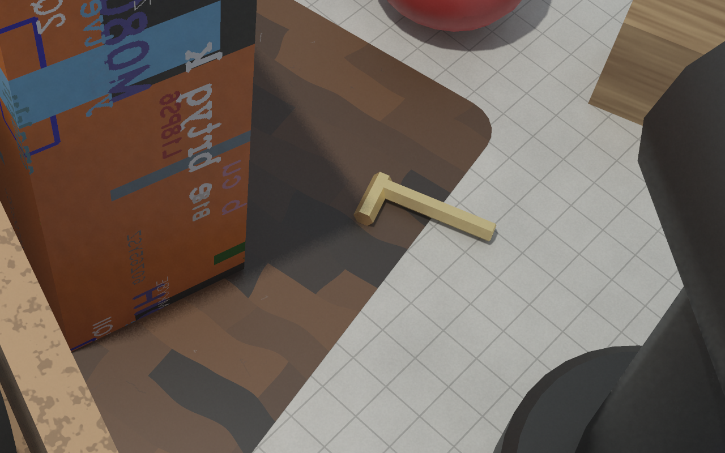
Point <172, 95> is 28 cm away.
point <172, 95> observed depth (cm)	28
